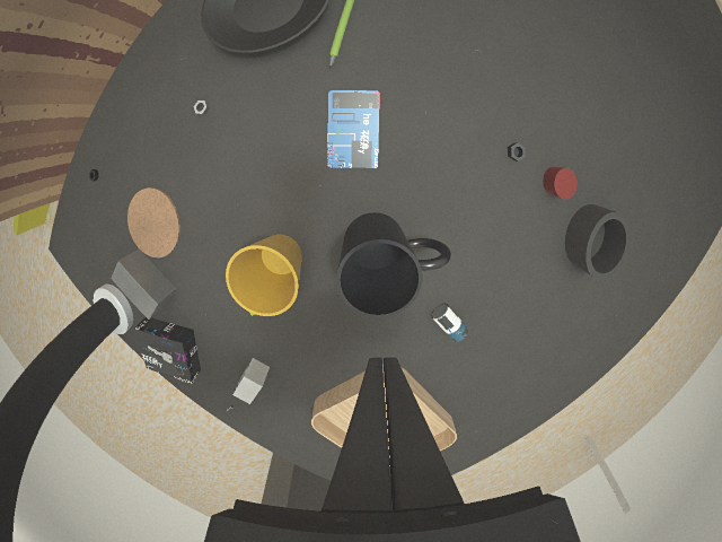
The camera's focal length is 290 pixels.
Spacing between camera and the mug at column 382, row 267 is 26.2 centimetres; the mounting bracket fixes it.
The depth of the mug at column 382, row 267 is 26.2 centimetres.
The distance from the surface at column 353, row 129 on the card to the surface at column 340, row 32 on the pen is 8.8 centimetres.
